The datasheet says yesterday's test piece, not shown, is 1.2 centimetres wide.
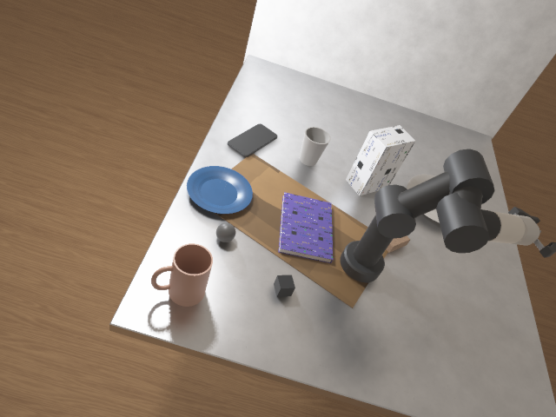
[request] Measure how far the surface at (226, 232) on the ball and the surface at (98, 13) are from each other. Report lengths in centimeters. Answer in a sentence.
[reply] The direct distance between the surface at (226, 232) on the ball and the surface at (98, 13) works out to 277.5 centimetres.
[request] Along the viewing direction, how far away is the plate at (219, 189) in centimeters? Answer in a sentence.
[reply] Seen from the camera, the plate at (219, 189) lies at a depth of 111.2 centimetres.
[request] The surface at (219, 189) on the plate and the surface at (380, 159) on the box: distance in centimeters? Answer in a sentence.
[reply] The Euclidean distance from the surface at (219, 189) on the plate to the surface at (380, 159) on the box measures 40 centimetres.
